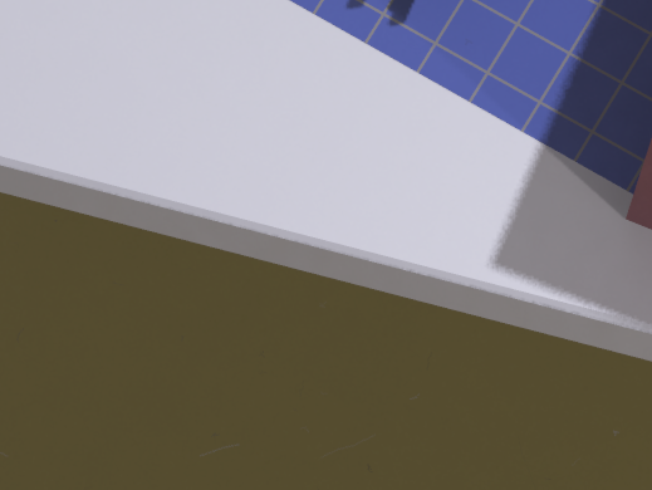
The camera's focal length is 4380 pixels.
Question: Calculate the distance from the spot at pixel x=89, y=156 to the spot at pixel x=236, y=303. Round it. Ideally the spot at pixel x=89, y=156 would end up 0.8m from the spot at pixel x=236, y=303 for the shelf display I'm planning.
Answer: It's about 0.7m.

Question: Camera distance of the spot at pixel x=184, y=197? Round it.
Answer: The camera is 1.2m from the spot at pixel x=184, y=197.

